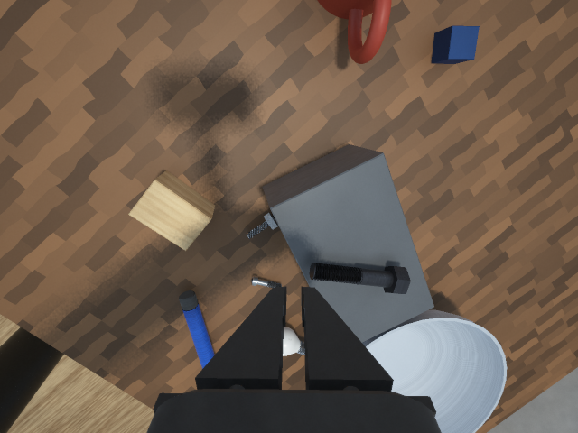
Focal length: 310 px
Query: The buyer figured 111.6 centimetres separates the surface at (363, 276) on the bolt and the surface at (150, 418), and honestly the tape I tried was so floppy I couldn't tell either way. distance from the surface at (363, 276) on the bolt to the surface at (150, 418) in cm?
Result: Close to 150.4 centimetres.
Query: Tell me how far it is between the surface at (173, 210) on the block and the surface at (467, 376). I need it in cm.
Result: Around 34.8 centimetres.
